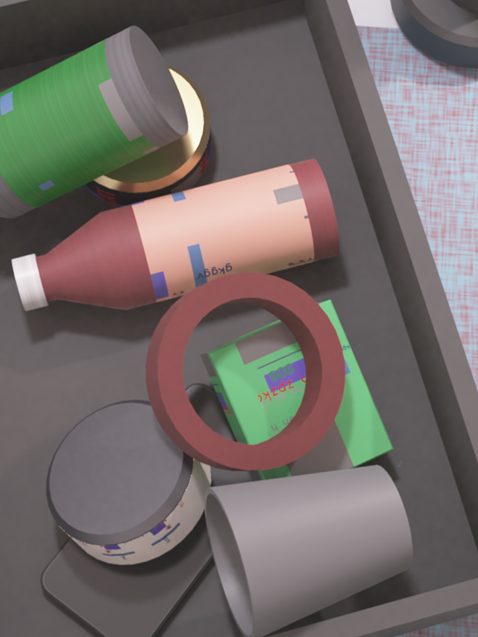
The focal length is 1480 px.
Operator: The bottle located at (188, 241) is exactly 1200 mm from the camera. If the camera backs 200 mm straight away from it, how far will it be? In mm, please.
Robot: 1400 mm.
